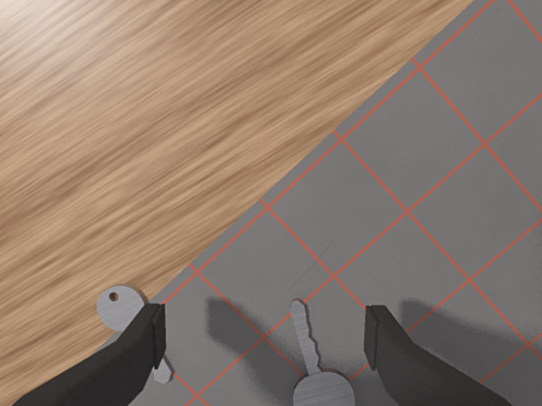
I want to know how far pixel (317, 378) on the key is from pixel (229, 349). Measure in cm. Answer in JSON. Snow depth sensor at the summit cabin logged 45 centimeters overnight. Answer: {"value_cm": 3.9}
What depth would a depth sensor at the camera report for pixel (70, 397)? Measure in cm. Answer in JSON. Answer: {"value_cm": 12}
